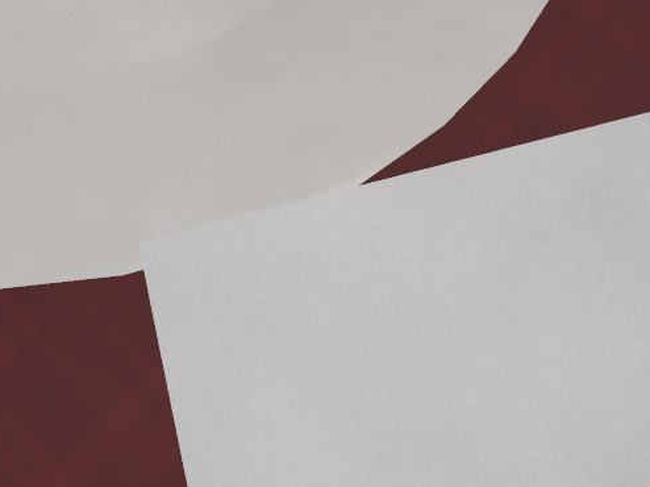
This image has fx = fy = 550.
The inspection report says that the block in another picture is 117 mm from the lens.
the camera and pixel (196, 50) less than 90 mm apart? no
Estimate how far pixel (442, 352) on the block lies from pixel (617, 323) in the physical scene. Close to 23 mm.
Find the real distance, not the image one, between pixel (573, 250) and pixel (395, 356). approx 27 mm
